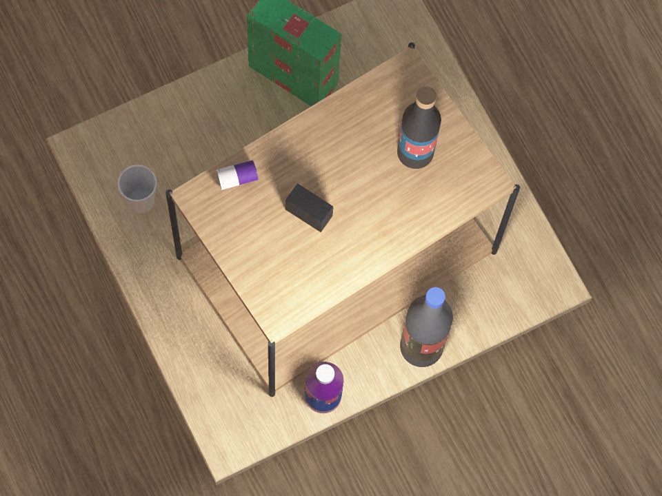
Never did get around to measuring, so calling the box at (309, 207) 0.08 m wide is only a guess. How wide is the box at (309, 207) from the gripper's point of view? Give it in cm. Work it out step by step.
Distance from the camera ≈ 291.9 cm
Opposite edges: (301, 219), (316, 195)
Apparent span = √((316 - 301)² + (219 - 195)²) = 28 px
Focal length ≈ 1860 px
Actual span = distance from the camera · apparent span / focal length = 291.9 · 28 / 1860 = 4.4 cm
